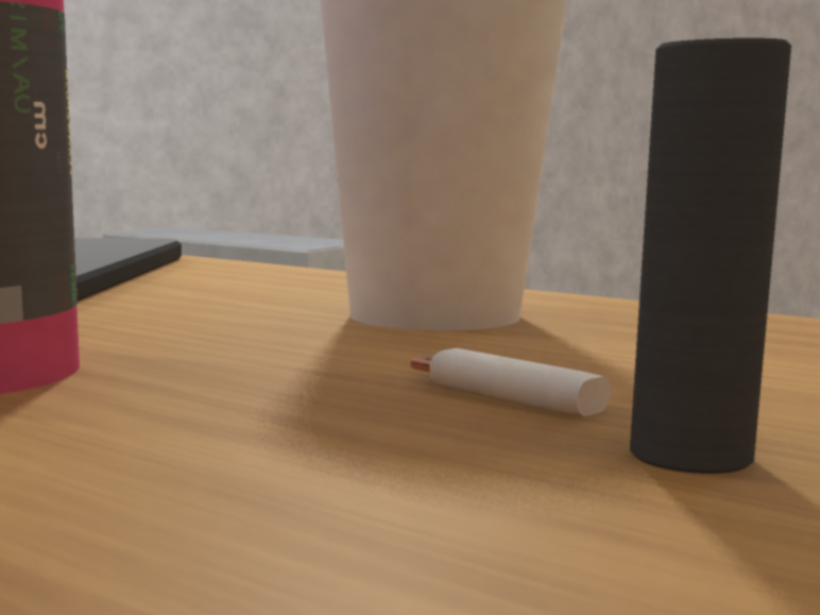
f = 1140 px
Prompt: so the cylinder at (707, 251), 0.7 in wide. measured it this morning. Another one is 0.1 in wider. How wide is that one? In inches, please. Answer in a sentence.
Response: That would be 0.8 in.

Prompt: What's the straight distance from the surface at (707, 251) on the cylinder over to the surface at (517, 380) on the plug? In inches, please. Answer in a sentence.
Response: Going straight from the surface at (707, 251) on the cylinder to the surface at (517, 380) on the plug covers 2.1 in.

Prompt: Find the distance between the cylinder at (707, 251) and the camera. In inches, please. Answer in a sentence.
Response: The camera is separated from the cylinder at (707, 251) by 6.4 in.

